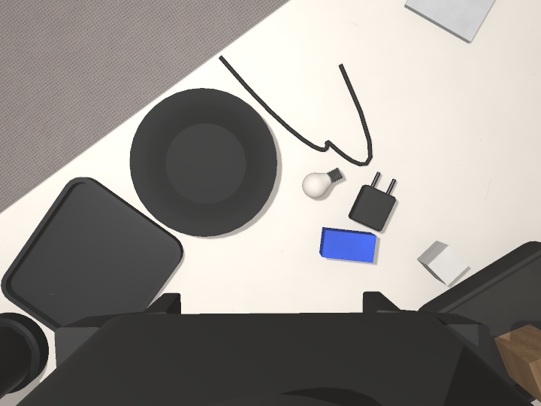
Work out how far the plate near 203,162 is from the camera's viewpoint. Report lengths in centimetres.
42.8

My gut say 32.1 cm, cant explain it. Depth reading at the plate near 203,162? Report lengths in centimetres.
42.8

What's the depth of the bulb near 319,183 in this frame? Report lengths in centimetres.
40.4

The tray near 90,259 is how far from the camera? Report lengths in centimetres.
43.7

